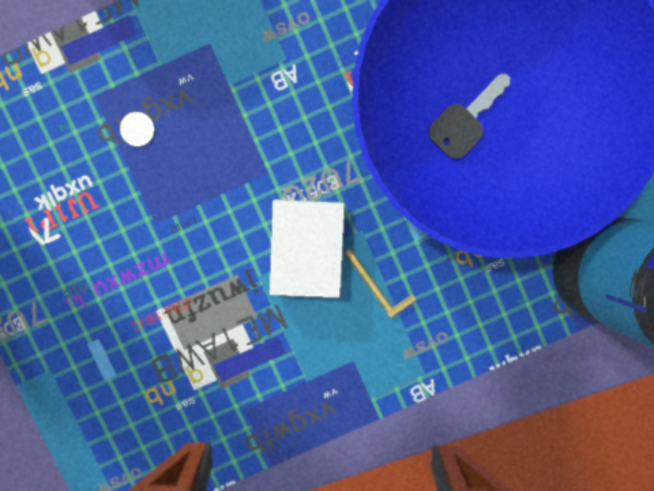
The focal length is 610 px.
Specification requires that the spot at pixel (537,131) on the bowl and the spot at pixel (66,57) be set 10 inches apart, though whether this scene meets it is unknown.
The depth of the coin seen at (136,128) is 13.3 inches.
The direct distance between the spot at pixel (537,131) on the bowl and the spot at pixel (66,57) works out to 10.4 inches.
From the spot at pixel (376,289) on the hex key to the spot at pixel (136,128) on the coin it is 6.4 inches.
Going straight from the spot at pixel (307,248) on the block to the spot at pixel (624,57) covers 7.5 inches.
